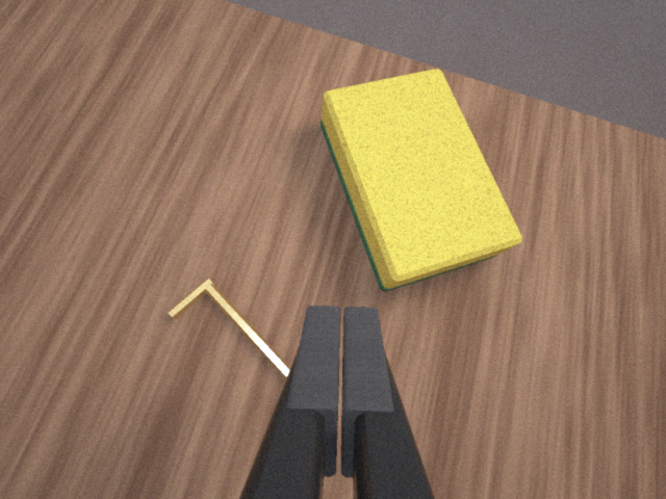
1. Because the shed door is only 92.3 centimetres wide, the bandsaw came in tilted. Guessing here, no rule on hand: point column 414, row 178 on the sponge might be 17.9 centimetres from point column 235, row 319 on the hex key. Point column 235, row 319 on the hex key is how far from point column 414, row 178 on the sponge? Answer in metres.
0.094 meters
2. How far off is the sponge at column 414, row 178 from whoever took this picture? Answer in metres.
0.155 meters
